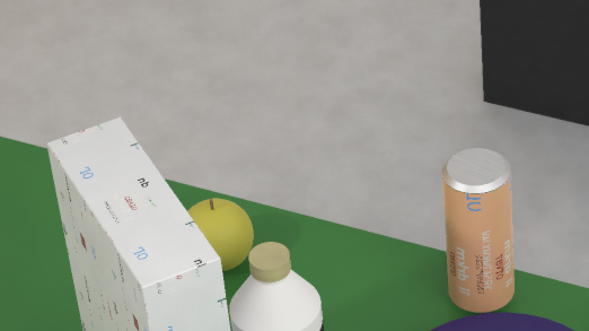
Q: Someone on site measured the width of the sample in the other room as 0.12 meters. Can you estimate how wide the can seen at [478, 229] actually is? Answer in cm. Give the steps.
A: Depth ≈ 193.0 cm
Edges: (446, 231), (512, 229)
Apparent size = sqrt((512 - 446)^2 + (231 - 229)^2) = 66 px
Focal length ≈ 2480 px
Physical size = depth * apparent size / focal length = 193.0 * 66 / 2480 = 5.1 cm
